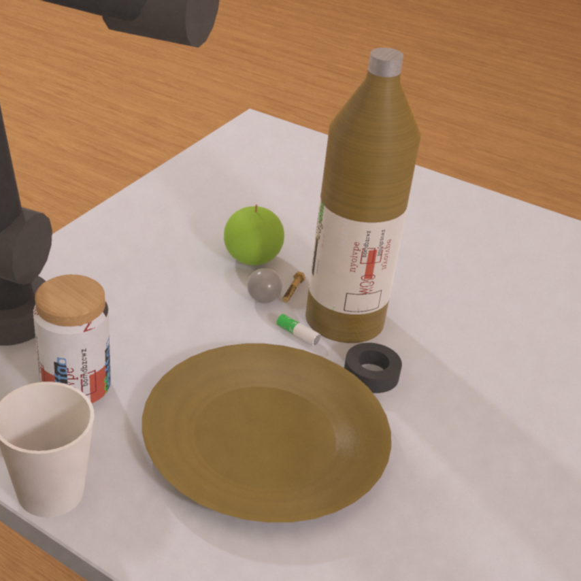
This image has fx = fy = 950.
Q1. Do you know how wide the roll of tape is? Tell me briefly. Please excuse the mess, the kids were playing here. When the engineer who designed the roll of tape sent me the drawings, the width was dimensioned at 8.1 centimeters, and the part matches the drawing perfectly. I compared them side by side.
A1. 8.1 centimeters

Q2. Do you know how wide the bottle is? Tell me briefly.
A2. 11.8 centimeters

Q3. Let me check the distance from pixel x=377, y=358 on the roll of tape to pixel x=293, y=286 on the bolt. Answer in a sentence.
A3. I get 19.9 centimeters.

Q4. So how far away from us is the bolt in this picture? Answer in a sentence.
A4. The camera is 149.4 centimeters from the bolt.

